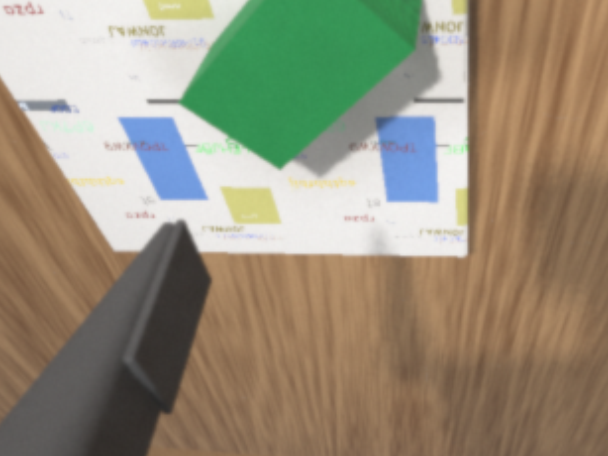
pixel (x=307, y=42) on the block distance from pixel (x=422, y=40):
5 centimetres.
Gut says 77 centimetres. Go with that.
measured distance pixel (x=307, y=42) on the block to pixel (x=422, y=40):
5 centimetres.
